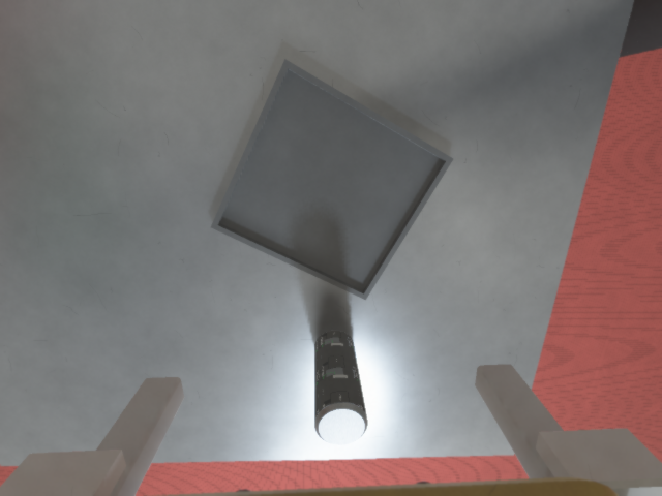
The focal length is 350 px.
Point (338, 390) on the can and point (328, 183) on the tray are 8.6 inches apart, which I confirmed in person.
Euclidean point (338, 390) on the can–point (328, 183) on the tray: 8.6 inches
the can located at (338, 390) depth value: 13.7 inches
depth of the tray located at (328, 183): 15.3 inches
